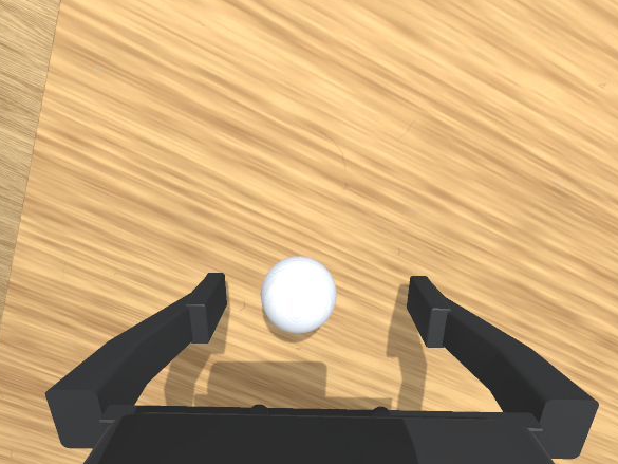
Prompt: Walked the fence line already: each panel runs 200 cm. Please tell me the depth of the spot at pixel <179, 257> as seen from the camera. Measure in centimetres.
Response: 18.4 cm from the camera.

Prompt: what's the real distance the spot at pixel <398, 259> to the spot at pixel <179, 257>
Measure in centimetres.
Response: Approximately 12.7 cm.

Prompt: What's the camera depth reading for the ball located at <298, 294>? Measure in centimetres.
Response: Estimated at 14.8 cm.

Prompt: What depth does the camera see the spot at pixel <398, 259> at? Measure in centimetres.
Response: That's 18.2 cm.

